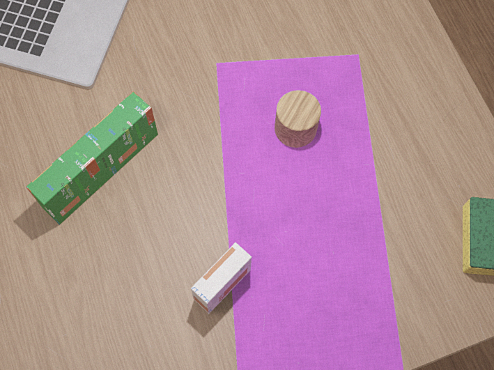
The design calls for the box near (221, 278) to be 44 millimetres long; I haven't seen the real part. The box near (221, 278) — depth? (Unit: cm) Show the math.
Physical size ≈ 8.3 cm
Edge pixels: (198, 302), (246, 252)
Size in the image = √((246 − 198)² + (302 − 252)²) = 69 px
Focal length ≈ 710 px
Depth = focal length × physical size ÷ size in the image = 710 × 8.3 ÷ 69 = 85.4 cm
